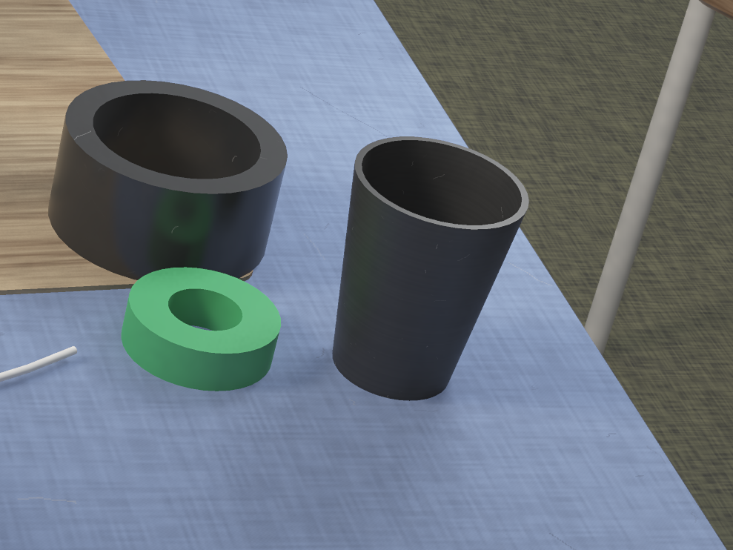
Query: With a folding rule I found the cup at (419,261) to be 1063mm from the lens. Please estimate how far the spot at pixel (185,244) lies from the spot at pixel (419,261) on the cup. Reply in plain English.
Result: Straight line: 127mm.
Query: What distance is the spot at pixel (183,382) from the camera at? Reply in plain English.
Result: 1079mm from the camera.
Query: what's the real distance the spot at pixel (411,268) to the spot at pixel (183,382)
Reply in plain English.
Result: Straight line: 112mm.
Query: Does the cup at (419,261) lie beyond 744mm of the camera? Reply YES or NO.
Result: YES
